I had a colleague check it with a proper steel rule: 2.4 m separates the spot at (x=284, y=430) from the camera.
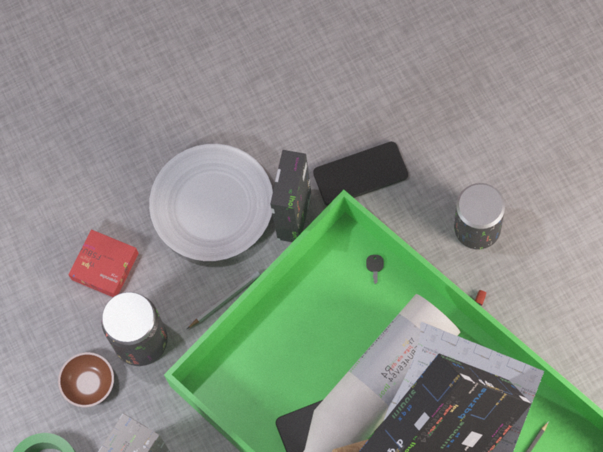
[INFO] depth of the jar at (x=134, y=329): 2.3 m
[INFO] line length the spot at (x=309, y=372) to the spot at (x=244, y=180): 0.3 m
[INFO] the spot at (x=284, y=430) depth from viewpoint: 2.4 m
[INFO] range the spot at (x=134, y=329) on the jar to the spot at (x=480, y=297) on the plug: 0.5 m
